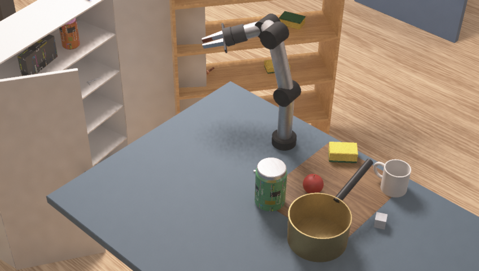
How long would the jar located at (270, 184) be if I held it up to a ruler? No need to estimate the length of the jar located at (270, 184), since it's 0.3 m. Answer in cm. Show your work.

Actual size = 30.0 cm, as given
No estimate is needed, so the answer is 30.0 cm.
